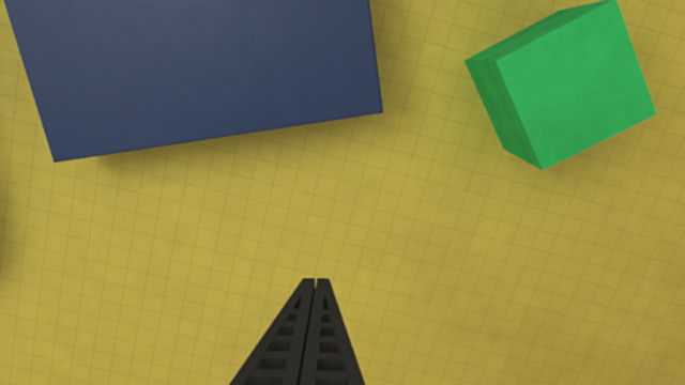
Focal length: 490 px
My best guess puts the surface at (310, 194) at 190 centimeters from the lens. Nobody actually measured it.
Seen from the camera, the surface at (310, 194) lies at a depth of 28.4 centimeters.
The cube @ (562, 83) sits 21.5 centimeters from the camera.
